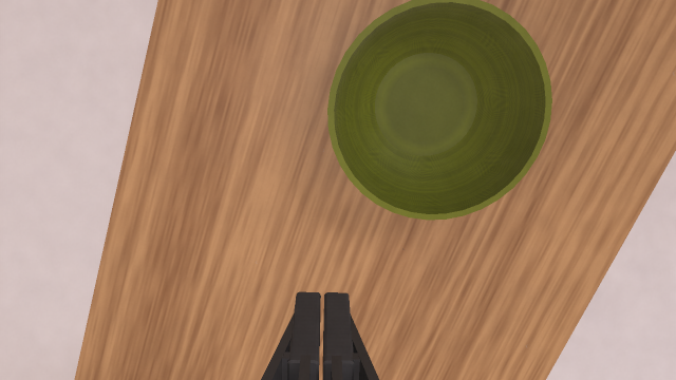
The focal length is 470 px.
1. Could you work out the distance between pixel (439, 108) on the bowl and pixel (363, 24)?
5.9 centimeters.
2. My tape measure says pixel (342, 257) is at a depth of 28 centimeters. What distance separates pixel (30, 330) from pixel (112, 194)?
10.9 centimeters.
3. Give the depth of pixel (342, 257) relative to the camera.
28 centimeters.
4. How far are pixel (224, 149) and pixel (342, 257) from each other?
9.2 centimeters.
